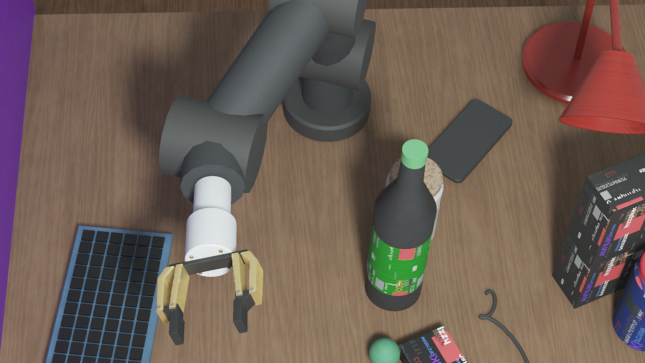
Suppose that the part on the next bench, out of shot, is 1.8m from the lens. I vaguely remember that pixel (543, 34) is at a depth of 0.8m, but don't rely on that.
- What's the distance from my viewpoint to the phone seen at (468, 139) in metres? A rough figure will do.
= 1.8
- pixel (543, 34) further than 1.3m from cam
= yes
